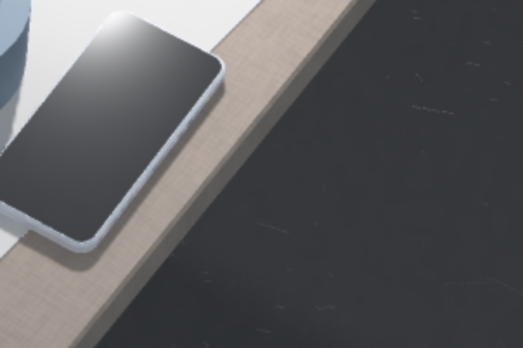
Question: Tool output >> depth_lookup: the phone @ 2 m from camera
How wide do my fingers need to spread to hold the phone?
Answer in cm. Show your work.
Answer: Depth ≈ 200.0 cm (as stated)
Edge pixels: (48, 90), (153, 170)
Size in pixels = √((153 − 48)² + (170 − 90)²) = 132 px
Focal length ≈ 3720 px
True size = depth × size in pixels / focal length = 200.0 × 132 / 3720 = 7.1 cm
